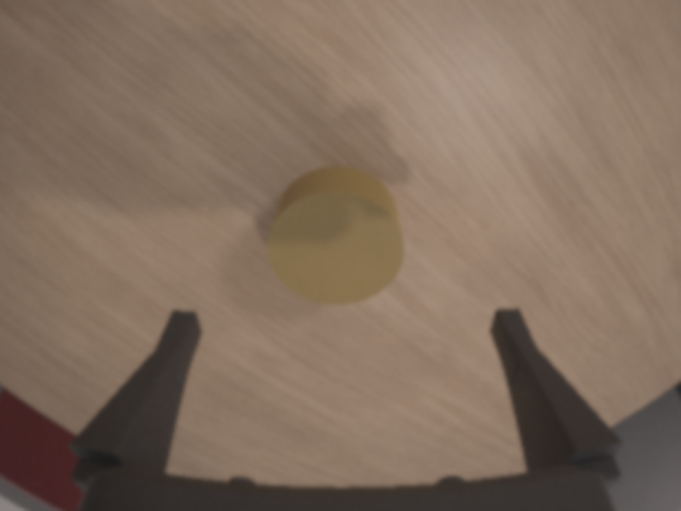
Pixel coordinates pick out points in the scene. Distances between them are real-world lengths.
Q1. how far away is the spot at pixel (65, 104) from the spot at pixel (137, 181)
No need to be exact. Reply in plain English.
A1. I get 0.05 meters.

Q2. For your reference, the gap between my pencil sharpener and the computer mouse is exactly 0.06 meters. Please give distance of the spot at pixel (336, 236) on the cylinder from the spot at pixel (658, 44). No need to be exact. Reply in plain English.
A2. About 0.17 meters apart.

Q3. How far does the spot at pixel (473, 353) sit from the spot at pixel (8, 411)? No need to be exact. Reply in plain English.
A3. Just about 1.61 meters.

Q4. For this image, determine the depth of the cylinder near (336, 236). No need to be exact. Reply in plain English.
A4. 0.17 meters or so.

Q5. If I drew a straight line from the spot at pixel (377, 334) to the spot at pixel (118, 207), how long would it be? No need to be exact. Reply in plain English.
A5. ~0.15 meters

